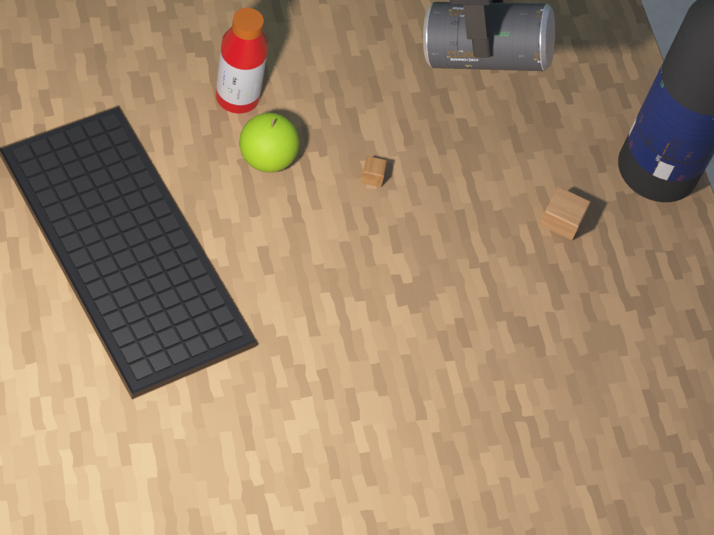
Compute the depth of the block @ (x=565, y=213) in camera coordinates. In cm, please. 172
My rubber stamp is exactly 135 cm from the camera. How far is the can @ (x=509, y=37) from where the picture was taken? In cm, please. 165
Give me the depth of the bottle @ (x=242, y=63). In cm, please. 169
